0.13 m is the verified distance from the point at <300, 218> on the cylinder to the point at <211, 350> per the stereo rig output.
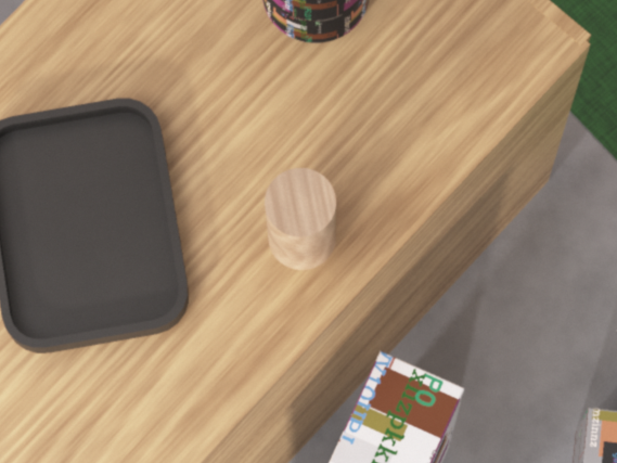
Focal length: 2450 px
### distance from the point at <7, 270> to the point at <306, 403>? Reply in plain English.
Going straight from the point at <7, 270> to the point at <306, 403> covers 0.29 m.

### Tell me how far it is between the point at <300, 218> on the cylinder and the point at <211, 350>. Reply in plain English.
The segment joining the point at <300, 218> on the cylinder and the point at <211, 350> has a length of 0.13 m.

